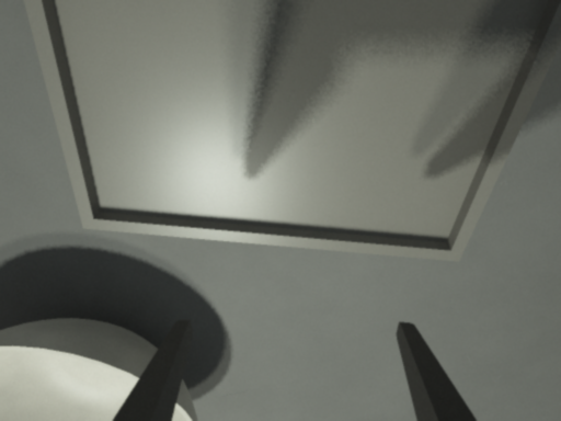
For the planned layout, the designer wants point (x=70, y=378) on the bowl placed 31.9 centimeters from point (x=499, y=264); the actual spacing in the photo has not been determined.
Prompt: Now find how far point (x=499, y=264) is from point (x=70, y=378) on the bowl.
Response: 32.1 centimeters

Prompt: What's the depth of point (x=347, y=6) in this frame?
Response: I'd estimate 13.9 centimeters.

